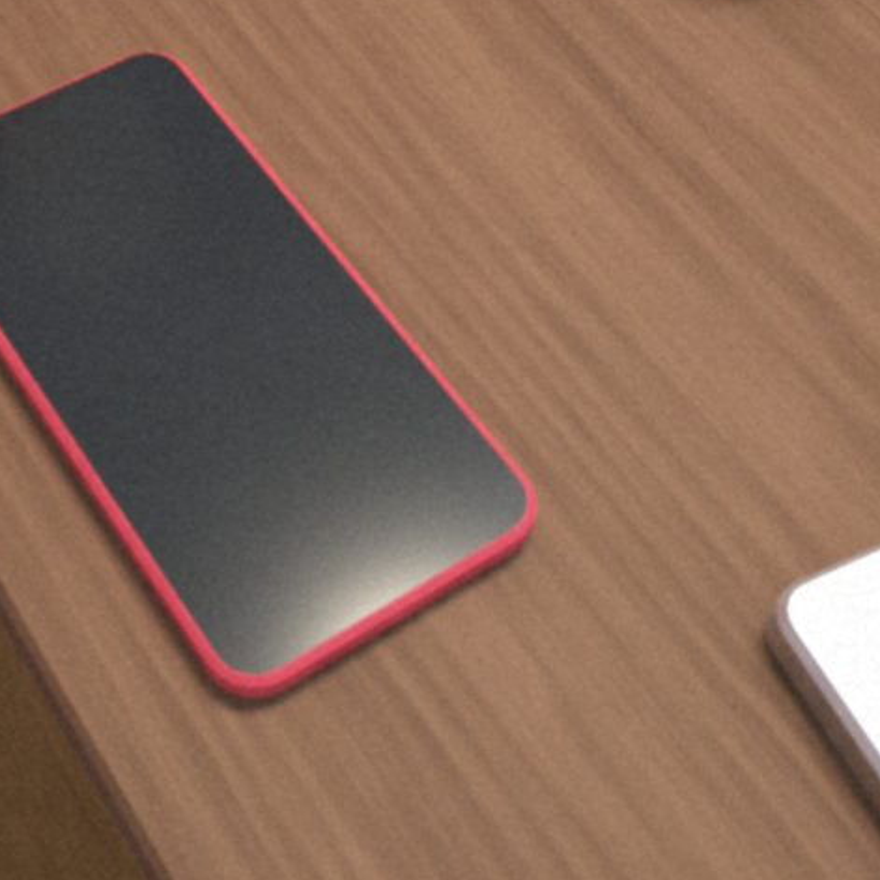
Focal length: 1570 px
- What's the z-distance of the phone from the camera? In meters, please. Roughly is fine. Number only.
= 0.34
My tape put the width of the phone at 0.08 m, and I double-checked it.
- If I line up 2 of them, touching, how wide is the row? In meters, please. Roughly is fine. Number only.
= 0.16
